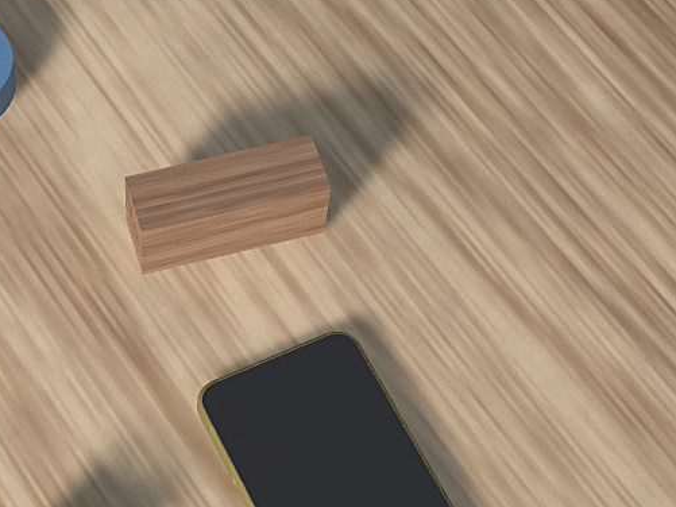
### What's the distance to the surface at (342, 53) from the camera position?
82.9 cm

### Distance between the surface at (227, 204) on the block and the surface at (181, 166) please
2.7 cm

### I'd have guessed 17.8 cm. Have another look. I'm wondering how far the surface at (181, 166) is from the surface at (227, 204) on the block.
2.7 cm

